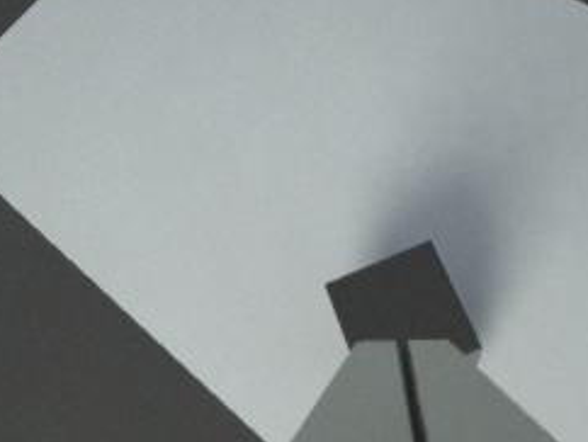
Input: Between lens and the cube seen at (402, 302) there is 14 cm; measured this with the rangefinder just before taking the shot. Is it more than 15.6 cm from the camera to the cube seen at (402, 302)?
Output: No
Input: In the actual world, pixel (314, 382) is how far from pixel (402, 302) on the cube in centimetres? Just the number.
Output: 4.3
